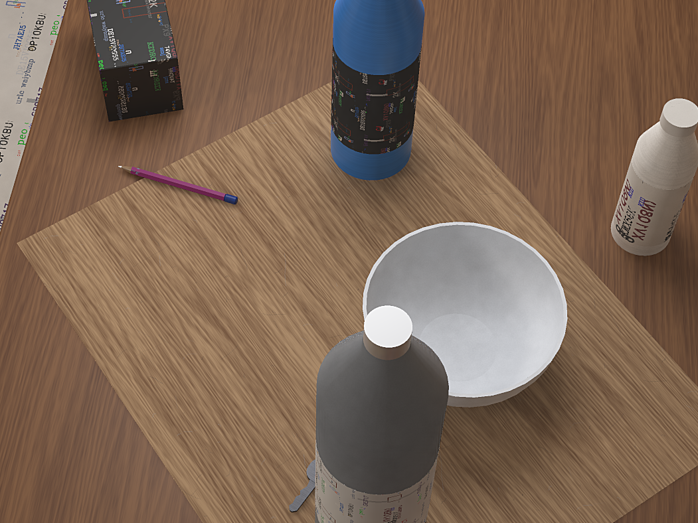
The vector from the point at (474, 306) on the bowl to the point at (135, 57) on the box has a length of 382 mm.
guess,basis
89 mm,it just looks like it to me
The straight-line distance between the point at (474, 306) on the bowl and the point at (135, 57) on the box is 382 mm.
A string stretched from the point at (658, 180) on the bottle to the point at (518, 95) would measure 232 mm.
